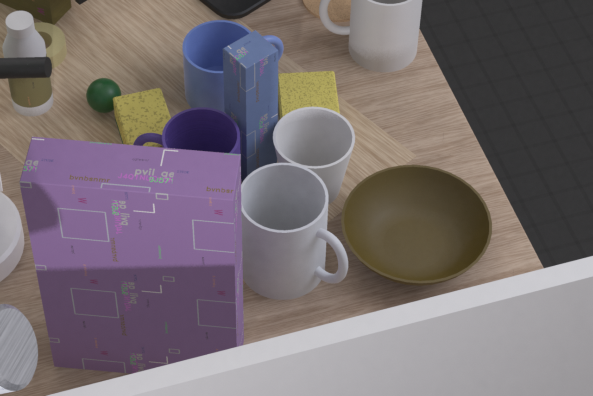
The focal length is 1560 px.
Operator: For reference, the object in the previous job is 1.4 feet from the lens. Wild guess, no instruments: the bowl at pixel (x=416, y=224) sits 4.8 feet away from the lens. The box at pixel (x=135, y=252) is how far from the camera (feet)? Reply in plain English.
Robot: Seen from the camera, the box at pixel (x=135, y=252) lies at a depth of 4.6 feet.
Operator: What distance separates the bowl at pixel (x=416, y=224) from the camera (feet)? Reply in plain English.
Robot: The bowl at pixel (x=416, y=224) sits 5.5 feet from the camera.
